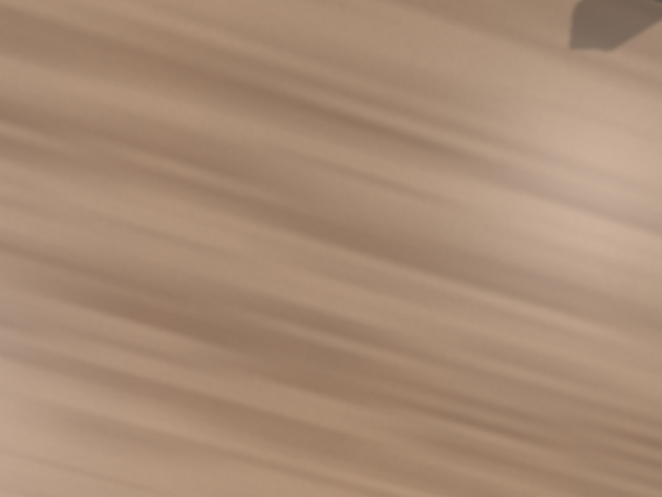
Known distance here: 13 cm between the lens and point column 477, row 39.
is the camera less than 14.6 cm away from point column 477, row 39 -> Yes.
